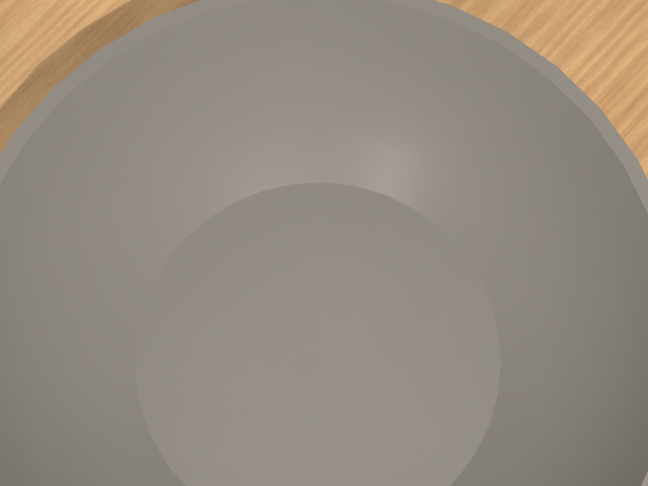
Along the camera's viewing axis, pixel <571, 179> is 12 in out.
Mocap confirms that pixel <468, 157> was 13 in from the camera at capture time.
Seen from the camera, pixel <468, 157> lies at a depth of 13 in.
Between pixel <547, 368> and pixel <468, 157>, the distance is 2 in.
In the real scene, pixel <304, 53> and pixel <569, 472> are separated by 4 in, point to point.
